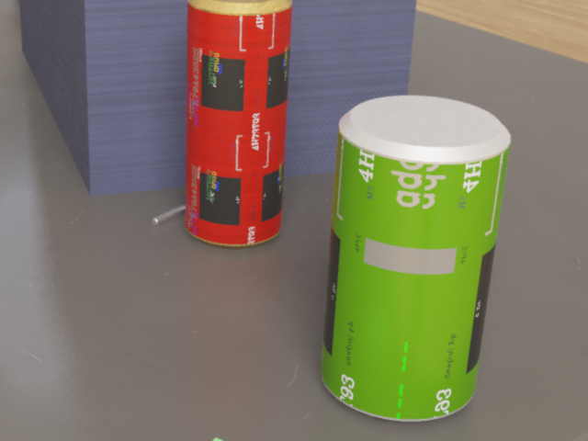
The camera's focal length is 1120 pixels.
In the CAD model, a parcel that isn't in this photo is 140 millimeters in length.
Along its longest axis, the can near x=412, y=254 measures 132 millimeters.
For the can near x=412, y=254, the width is 64 millimeters.
